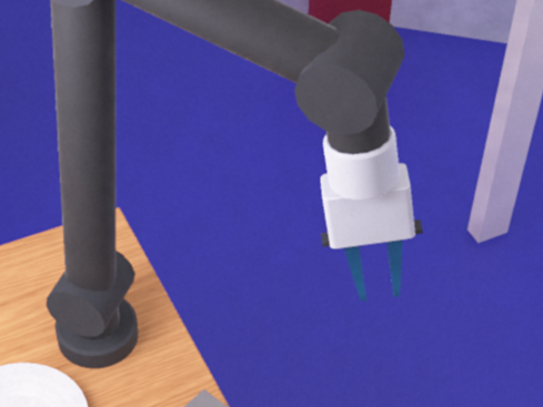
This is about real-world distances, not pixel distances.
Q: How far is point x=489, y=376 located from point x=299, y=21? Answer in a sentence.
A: That's roughly 154.6 centimeters.
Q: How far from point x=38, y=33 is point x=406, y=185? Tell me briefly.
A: About 225.3 centimeters, straight-line.
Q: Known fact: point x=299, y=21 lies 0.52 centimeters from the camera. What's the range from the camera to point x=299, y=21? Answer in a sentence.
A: It looks closer to 103.3 centimeters, so I'd double-check that 0.52 centimeters.
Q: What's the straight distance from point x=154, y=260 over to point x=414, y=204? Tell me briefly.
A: Around 63.3 centimeters.
